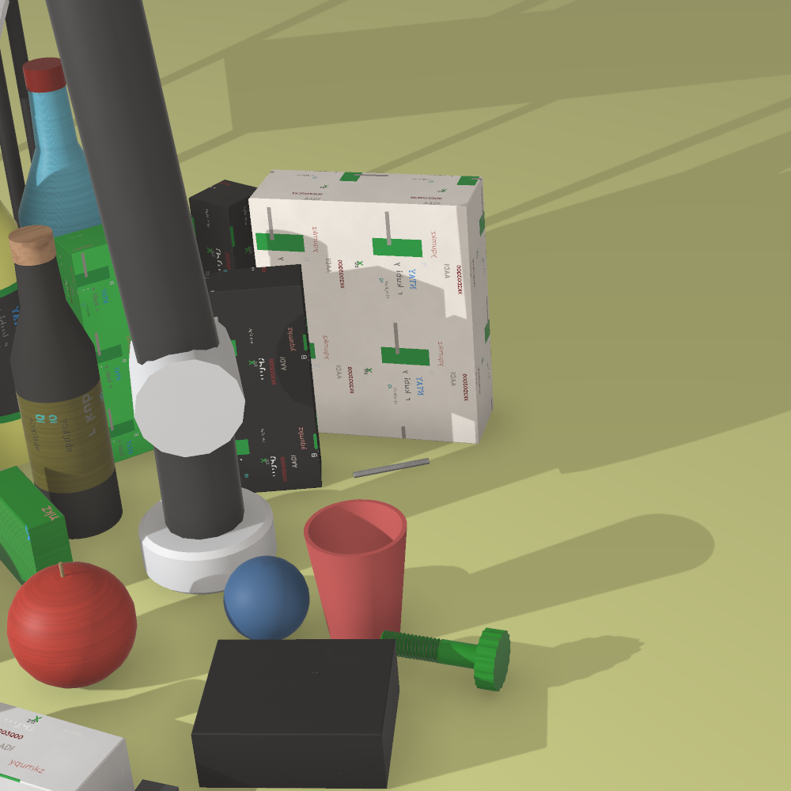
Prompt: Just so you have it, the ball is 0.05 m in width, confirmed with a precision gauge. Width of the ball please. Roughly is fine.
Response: Using the given value, 0.05 m.

